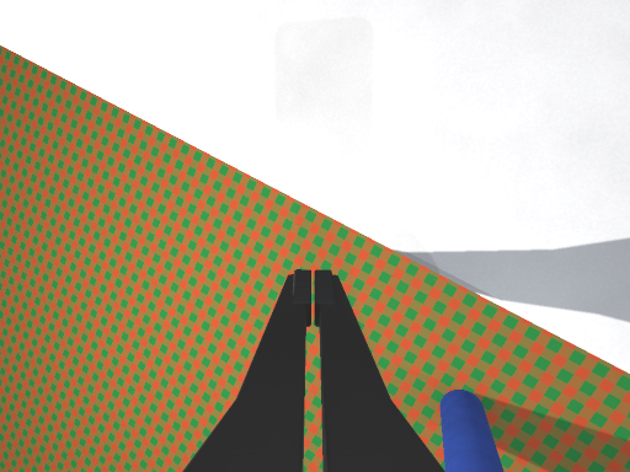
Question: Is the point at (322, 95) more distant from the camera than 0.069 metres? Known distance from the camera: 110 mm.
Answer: yes

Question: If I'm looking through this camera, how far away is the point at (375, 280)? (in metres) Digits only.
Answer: 0.693

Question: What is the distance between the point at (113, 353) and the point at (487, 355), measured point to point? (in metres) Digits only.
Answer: 0.884

